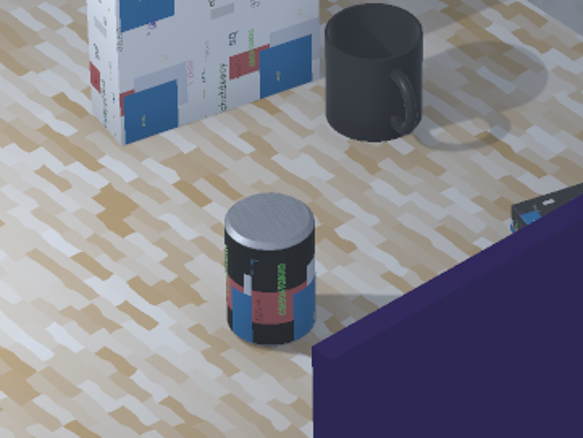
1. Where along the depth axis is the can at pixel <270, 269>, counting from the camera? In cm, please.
400
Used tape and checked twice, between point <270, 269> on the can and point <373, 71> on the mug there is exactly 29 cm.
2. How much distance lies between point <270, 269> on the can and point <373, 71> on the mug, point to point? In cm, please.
29
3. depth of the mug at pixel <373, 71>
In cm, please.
416
